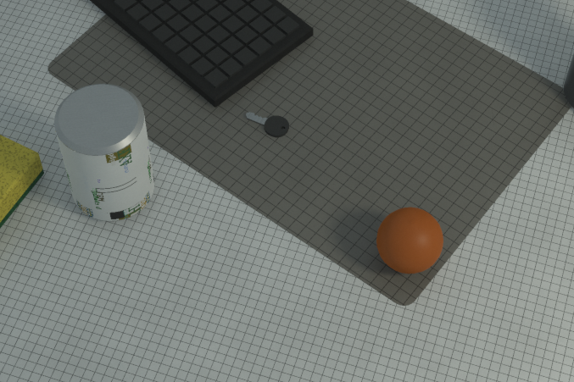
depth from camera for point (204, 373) 97.6 cm
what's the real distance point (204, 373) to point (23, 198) 23.9 cm
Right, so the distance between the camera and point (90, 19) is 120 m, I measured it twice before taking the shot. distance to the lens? About 118.7 cm, going by the photo. Is 120 m a typo?
